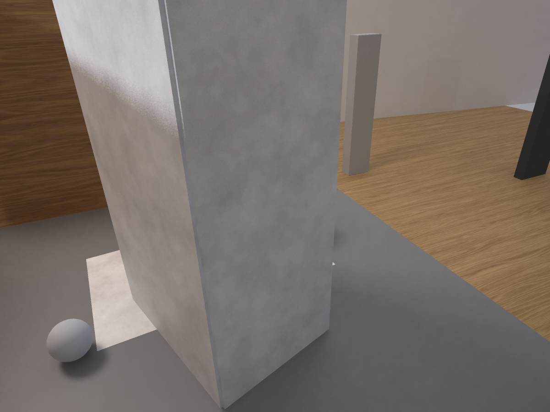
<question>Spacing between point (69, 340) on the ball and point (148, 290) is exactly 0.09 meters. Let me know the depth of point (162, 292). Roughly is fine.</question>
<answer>0.38 meters</answer>
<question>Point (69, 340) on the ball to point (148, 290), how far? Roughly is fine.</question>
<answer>0.09 meters</answer>
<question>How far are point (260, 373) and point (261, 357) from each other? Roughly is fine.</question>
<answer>0.02 meters</answer>
